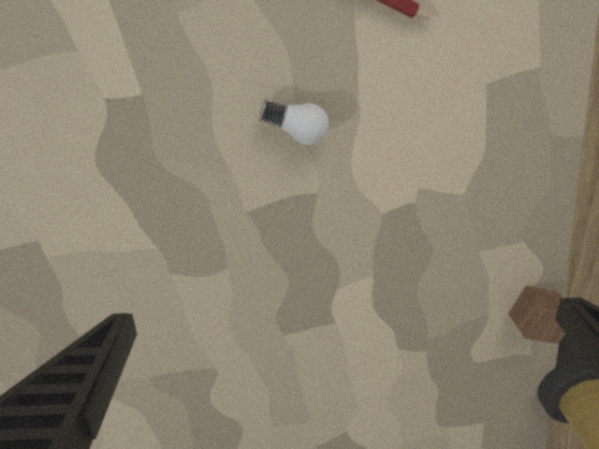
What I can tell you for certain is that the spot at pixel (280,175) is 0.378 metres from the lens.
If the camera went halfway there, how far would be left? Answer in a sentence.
That comes to 0.189 metres.
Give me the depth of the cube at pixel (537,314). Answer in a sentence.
It's 0.429 metres away.
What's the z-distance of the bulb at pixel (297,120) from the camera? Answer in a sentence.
The camera is 0.33 metres from the bulb at pixel (297,120).
